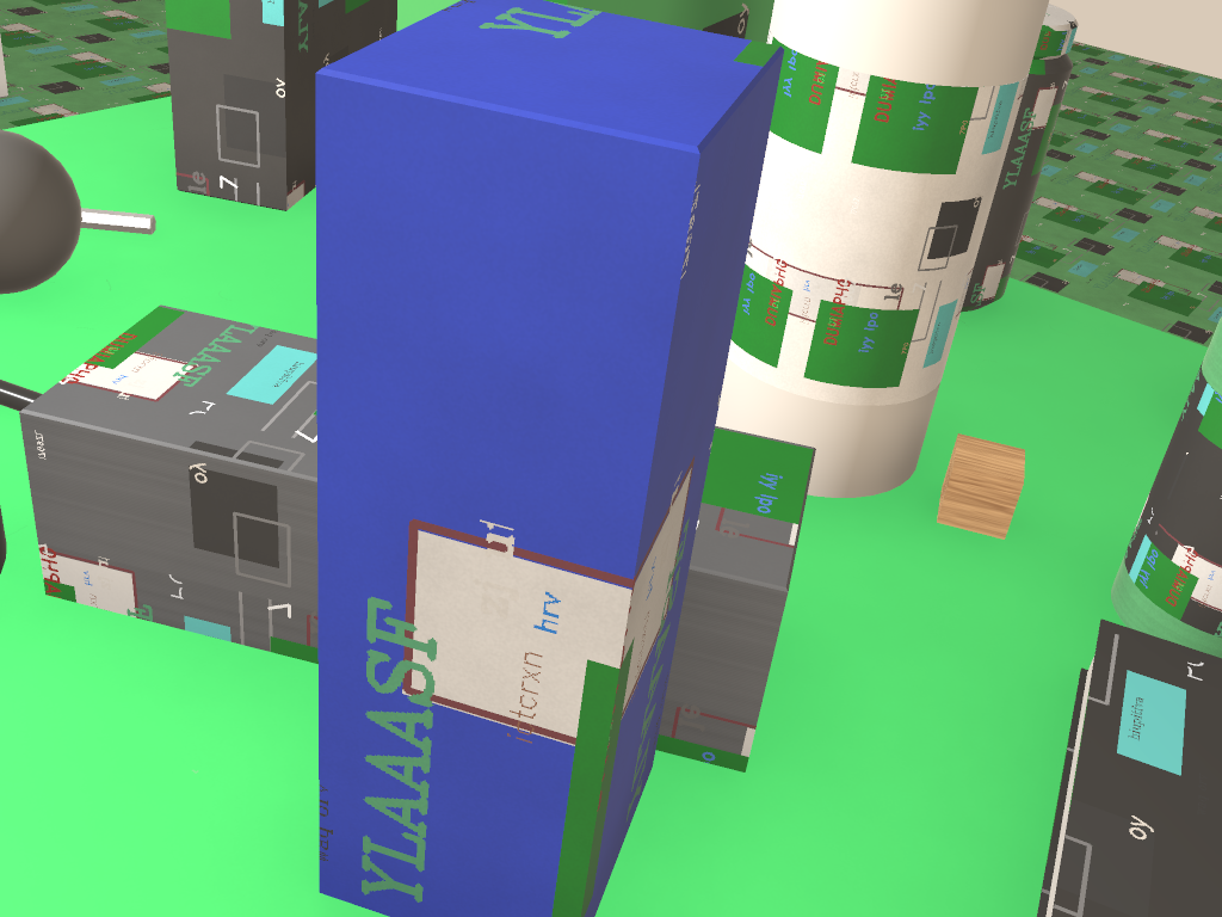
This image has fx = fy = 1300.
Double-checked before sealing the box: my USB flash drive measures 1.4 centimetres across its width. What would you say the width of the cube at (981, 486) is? 2.6 centimetres
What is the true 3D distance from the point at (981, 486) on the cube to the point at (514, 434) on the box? 28.2 centimetres
